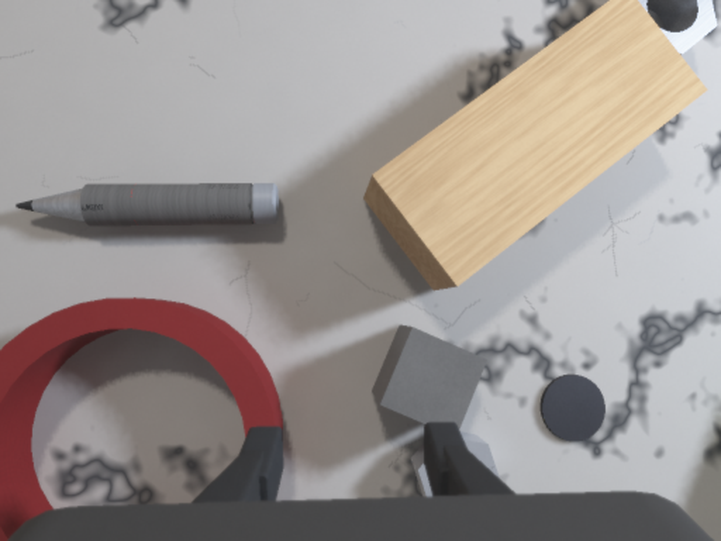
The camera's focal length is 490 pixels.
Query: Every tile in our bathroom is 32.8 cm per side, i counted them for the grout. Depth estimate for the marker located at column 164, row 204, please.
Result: 16.6 cm
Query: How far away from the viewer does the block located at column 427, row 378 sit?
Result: 15.6 cm
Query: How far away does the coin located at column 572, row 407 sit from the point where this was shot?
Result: 18.4 cm
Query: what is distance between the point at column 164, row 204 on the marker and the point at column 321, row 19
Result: 9.4 cm
